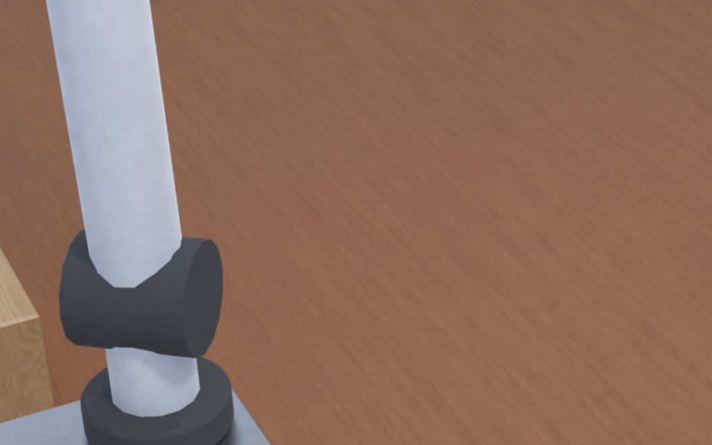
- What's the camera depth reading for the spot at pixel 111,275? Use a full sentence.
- The z-distance from the camera to the spot at pixel 111,275 is 1.53m.
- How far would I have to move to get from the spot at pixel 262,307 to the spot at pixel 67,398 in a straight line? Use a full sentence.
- Between the spot at pixel 262,307 and the spot at pixel 67,398, the distance is 0.36m.
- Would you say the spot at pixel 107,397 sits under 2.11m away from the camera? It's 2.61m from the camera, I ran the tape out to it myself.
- No.
